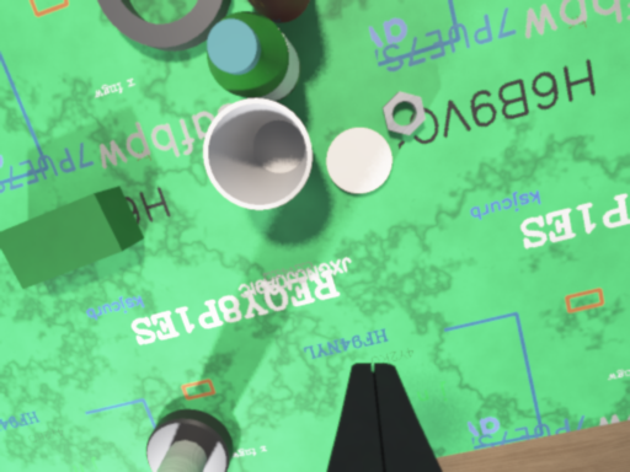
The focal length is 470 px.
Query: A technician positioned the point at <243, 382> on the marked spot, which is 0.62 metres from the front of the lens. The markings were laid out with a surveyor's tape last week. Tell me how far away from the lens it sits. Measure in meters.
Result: 0.62 metres.
